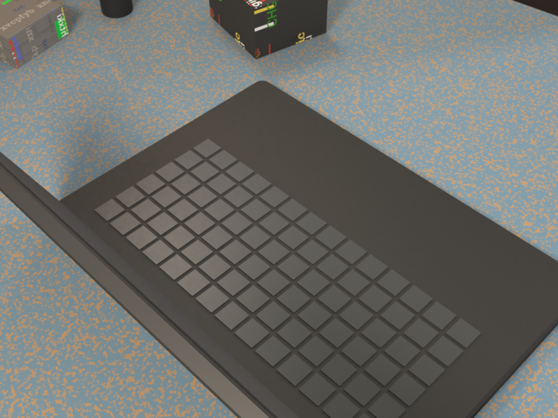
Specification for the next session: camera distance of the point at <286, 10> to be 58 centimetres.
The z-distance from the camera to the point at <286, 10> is 69 centimetres.
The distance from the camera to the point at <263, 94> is 65 centimetres.
